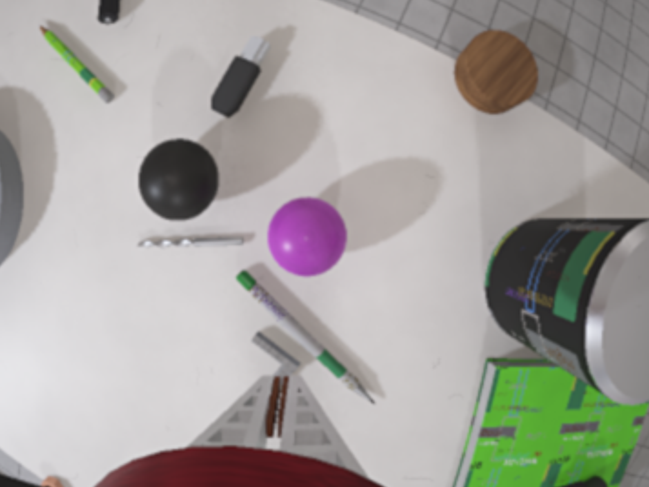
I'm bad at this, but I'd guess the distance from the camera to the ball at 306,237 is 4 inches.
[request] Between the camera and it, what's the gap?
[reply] 7 inches
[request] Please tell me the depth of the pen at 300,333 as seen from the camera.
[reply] 9 inches
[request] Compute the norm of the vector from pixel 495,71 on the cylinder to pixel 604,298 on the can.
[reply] 5 inches
